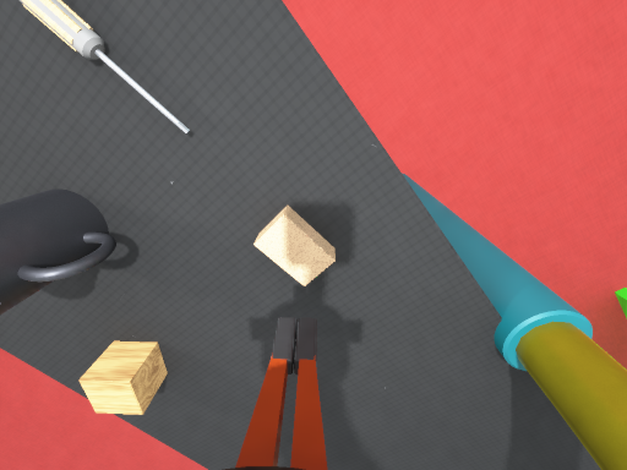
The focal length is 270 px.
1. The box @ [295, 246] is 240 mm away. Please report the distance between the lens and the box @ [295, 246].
240 mm
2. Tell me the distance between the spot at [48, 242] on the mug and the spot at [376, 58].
approx. 802 mm
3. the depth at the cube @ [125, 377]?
approx. 286 mm
